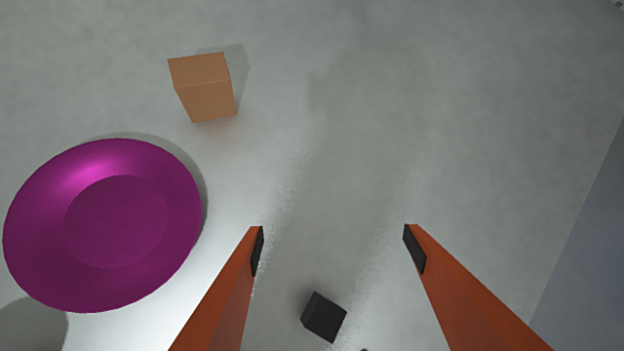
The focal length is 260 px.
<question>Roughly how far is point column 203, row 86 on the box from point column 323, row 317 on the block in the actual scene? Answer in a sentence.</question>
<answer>A string stretched from point column 203, row 86 on the box to point column 323, row 317 on the block would measure 311 millimetres.</answer>
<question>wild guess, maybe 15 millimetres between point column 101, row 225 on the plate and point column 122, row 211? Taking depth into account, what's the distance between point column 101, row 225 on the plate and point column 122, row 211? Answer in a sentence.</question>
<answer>From point column 101, row 225 on the plate to point column 122, row 211 it is 27 millimetres.</answer>
